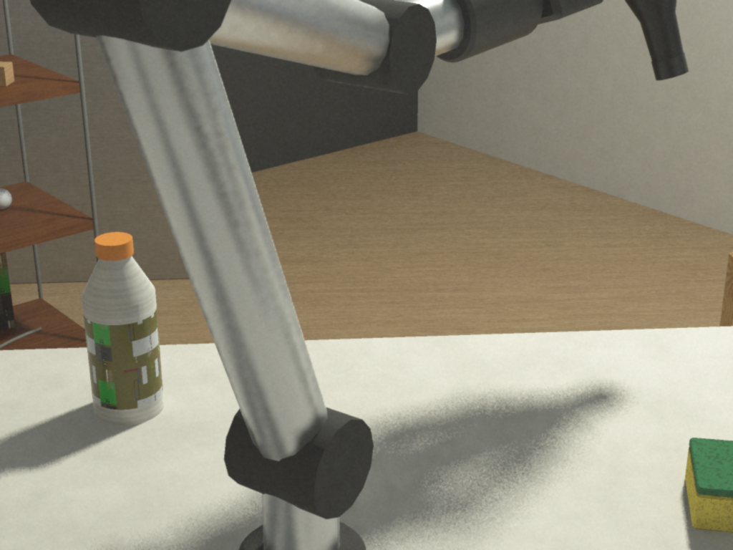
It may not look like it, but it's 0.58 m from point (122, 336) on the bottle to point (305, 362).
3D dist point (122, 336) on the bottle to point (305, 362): 0.58 m
